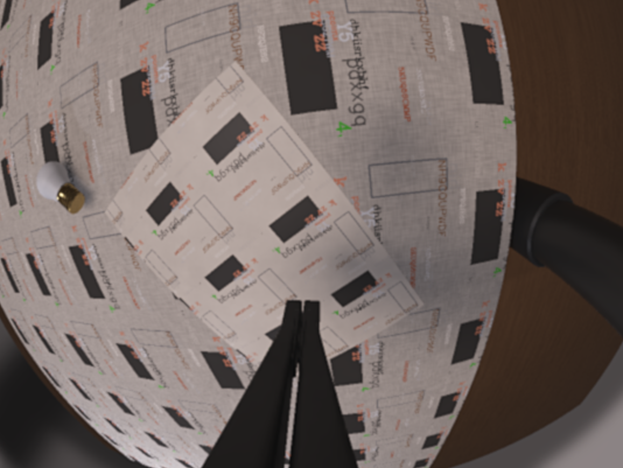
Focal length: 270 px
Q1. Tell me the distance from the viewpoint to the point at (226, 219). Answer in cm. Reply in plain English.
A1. Measured from the camera, the point at (226, 219) is 23.3 cm away.

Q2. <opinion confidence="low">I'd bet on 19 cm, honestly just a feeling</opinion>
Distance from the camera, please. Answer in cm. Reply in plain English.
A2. In camera coordinates, the point at (226, 219) has a depth of 23.3 cm.

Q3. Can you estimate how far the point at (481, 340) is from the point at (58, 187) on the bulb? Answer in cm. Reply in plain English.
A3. Going straight from the point at (58, 187) on the bulb to the point at (481, 340) covers 53.8 cm.

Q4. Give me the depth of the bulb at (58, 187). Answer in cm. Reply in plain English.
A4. The z-distance from the camera to the bulb at (58, 187) is 19.1 cm.

